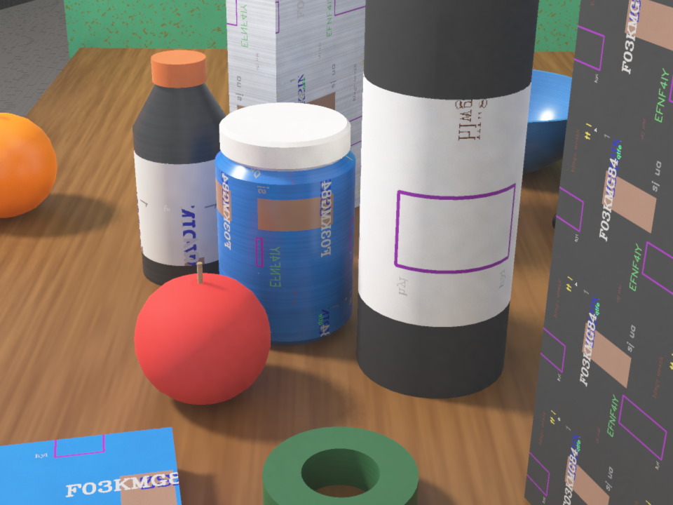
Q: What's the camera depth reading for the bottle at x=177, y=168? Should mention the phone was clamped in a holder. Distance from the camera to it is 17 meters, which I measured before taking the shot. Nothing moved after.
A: 17 meters can't be right. It looks like about 0.572 meters.
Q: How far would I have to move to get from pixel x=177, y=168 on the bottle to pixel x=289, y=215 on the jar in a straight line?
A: 0.094 meters.
